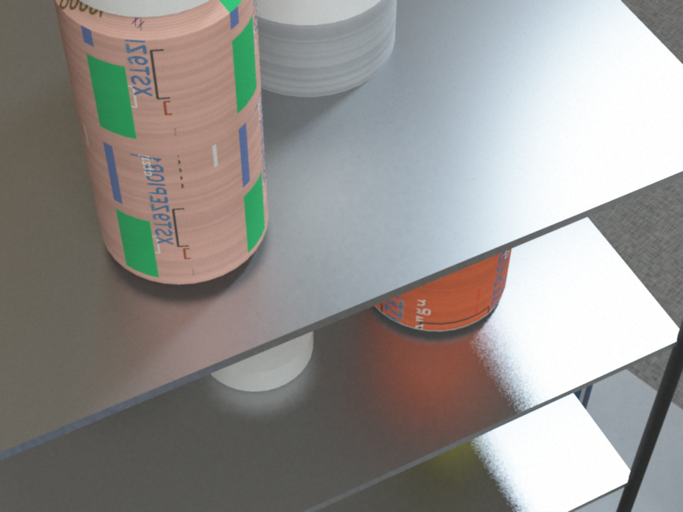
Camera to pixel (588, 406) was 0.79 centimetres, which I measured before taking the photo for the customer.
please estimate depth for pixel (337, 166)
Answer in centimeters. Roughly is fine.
I'd say 55 centimetres.

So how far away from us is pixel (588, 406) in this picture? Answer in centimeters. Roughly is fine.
Roughly 98 centimetres. The 0.79 centimetres figure must have the wrong number or unit.

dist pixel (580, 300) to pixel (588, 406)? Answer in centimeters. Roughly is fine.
That's roughly 31 centimetres.

